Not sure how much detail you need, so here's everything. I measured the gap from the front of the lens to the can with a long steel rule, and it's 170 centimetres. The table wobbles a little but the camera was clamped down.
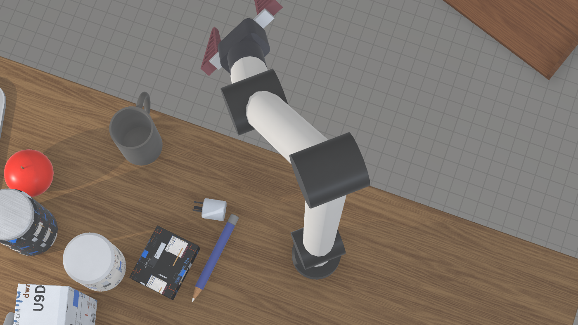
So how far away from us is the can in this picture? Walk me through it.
Depth ≈ 170.0 cm, as given
Answer: 170.0 cm
